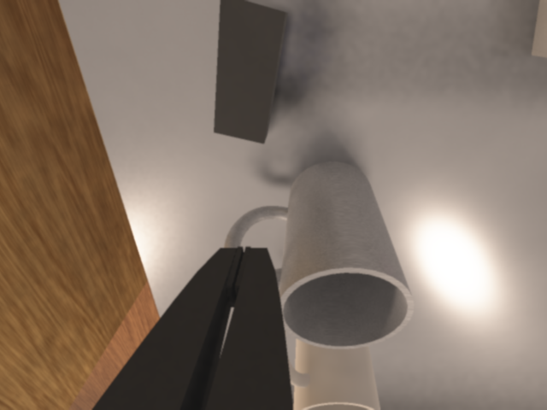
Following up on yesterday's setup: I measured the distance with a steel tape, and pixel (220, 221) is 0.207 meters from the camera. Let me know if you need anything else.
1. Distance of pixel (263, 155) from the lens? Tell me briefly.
The scene depth at pixel (263, 155) is 0.172 meters.
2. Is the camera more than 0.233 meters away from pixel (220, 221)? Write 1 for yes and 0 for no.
0
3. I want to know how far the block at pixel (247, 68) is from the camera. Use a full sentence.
The z-distance from the camera to the block at pixel (247, 68) is 0.131 meters.
